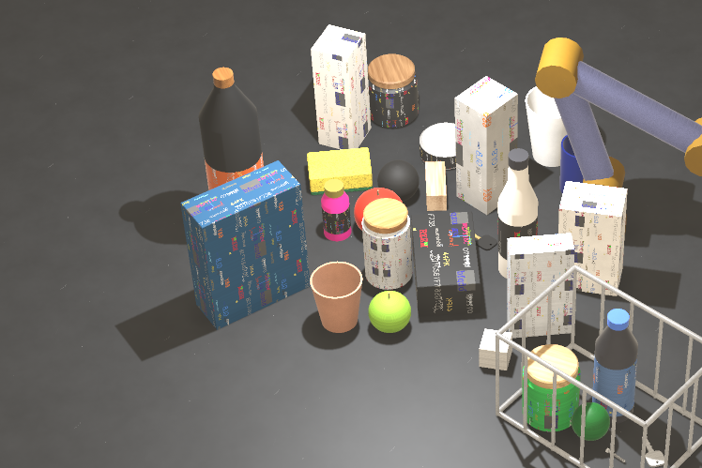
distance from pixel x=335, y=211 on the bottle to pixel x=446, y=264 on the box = 0.21 metres
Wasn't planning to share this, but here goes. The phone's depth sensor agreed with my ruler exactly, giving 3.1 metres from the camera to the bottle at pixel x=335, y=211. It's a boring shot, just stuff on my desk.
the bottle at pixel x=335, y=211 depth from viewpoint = 3.1 metres
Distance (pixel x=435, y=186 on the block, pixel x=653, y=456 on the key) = 0.63 metres
